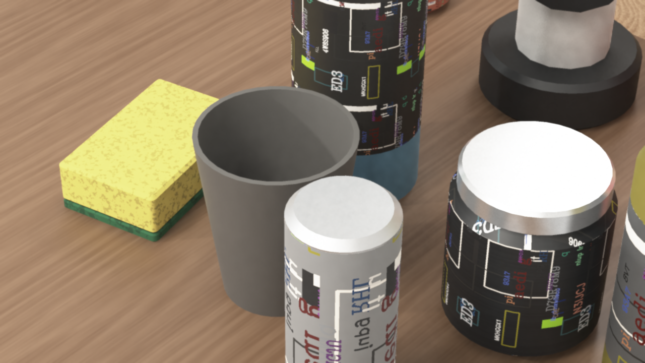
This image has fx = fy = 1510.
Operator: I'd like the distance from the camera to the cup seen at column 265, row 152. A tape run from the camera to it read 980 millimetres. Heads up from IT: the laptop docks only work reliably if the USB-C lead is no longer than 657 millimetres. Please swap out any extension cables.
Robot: 980 millimetres.
